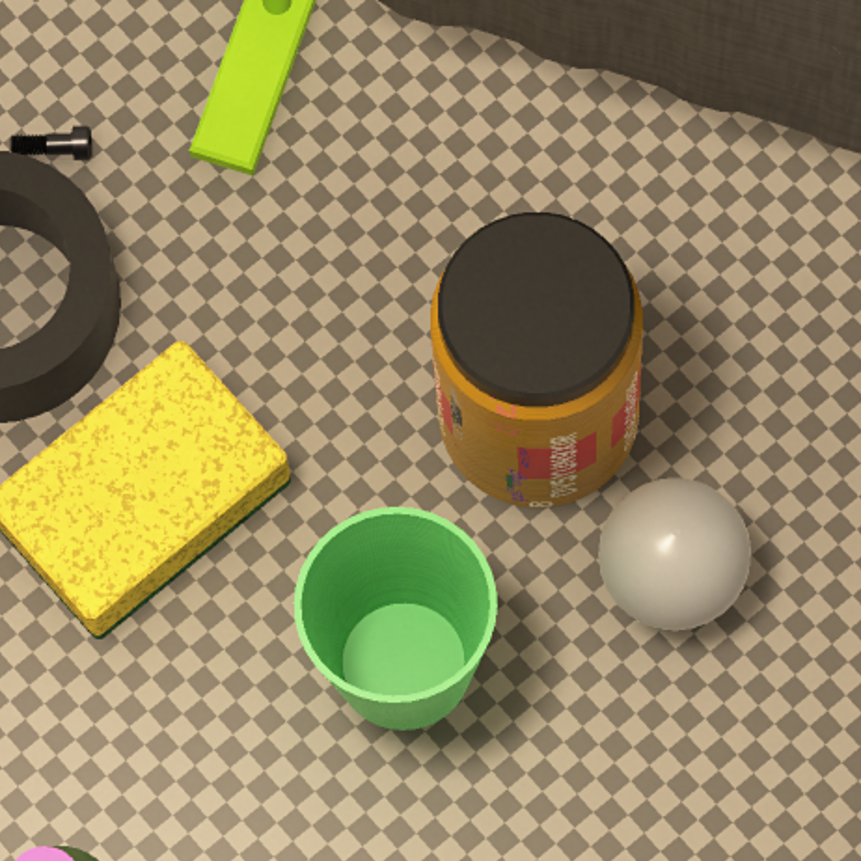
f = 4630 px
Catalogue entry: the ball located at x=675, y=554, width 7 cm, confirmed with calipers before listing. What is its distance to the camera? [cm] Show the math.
Physical size = 7.0 cm (your figure)
Endpoints: (599, 553), (750, 553)
Apparent size = 750 - 599 = 151 px
Distance = focal length * physical size / apparent size = 4630 * 7.0 / 151 = 214.6 cm
